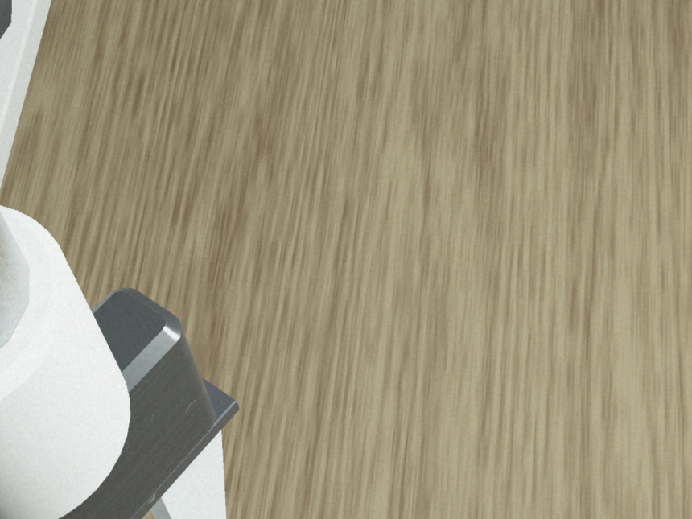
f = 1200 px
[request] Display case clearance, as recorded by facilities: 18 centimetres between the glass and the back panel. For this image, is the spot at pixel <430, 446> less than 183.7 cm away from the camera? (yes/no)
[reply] yes
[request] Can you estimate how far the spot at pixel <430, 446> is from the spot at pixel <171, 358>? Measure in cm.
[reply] 94.9
